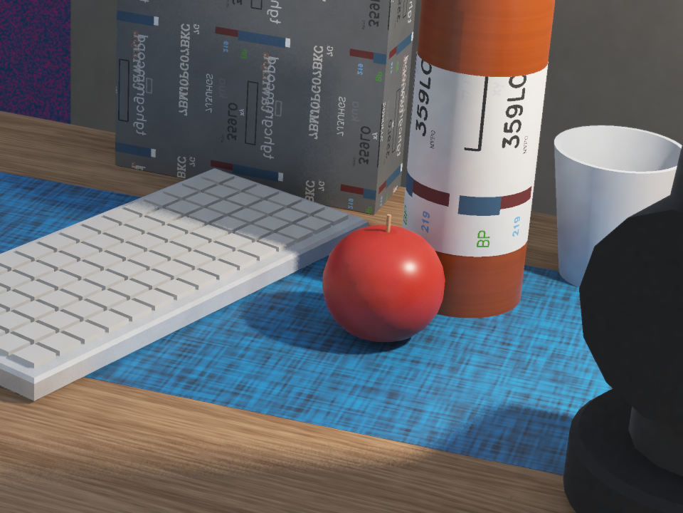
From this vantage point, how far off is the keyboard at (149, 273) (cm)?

103

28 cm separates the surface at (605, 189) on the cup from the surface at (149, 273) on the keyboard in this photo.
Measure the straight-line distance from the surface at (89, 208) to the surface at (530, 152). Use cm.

32

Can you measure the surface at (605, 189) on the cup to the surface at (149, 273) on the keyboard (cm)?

28

